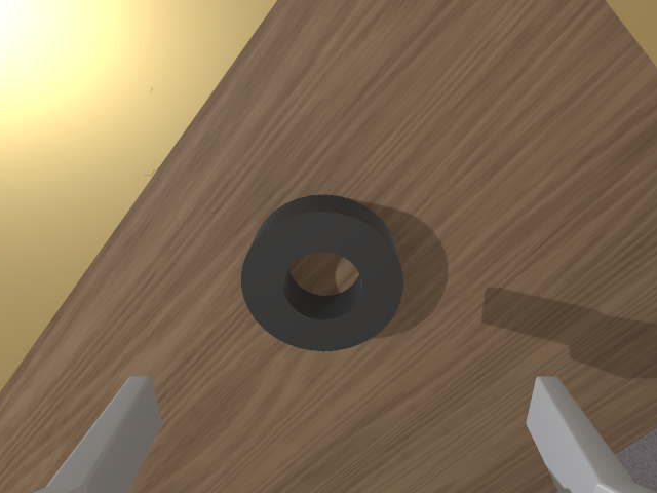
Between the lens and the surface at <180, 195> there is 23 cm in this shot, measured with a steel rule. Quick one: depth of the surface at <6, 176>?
23 cm

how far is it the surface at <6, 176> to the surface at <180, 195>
8.3 cm

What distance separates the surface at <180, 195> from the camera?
23 cm

